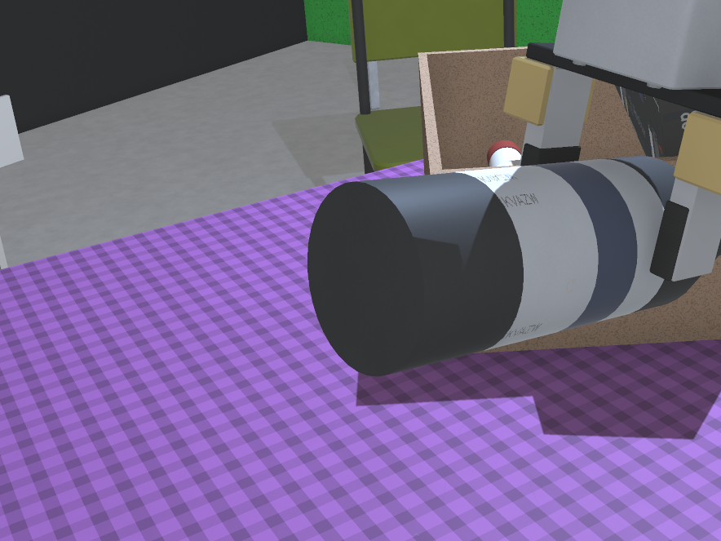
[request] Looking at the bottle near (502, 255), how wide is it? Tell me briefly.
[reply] Somewhere near 2.3 inches.
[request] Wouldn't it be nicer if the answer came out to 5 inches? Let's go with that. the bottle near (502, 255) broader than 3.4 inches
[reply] no
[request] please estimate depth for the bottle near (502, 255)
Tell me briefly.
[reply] Approximately 11.4 inches.
